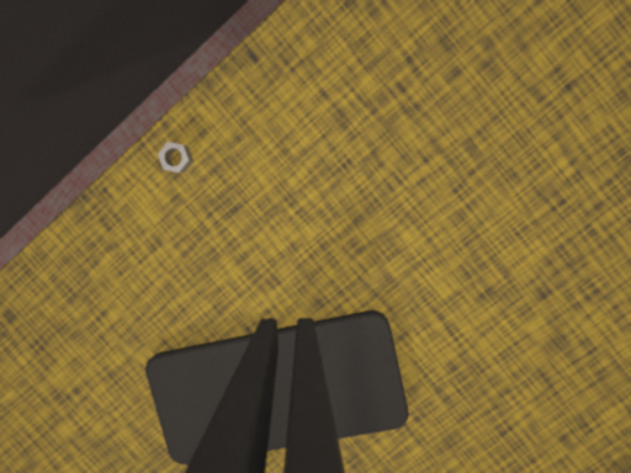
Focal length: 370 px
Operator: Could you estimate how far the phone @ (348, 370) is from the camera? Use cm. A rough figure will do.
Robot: 22cm
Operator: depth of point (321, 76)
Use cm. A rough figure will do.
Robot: 21cm
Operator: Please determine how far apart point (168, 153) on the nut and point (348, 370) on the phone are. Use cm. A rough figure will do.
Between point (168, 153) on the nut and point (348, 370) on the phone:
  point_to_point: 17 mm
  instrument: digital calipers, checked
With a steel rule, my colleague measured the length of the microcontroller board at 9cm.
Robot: I think there's been a mix-up: it looks like 17cm, not 17 mm.
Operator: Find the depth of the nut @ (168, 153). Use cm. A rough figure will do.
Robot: 22cm
